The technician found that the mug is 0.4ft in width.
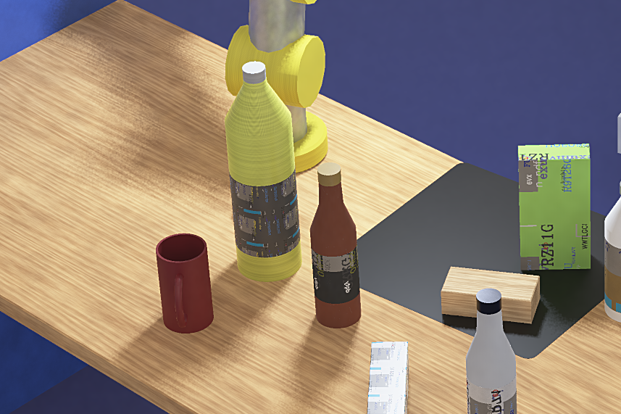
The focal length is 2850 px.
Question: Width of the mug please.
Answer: 0.4ft

